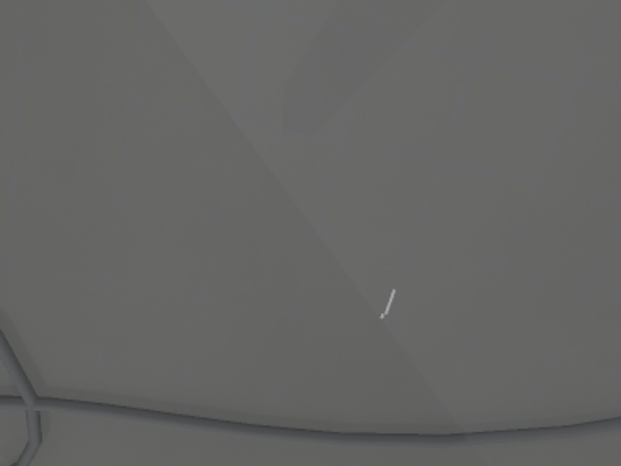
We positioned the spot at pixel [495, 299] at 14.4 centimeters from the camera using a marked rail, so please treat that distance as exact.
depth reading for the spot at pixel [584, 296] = 14.5 centimeters
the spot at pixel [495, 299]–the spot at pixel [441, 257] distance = 1.6 centimeters
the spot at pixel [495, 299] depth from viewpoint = 14.4 centimeters
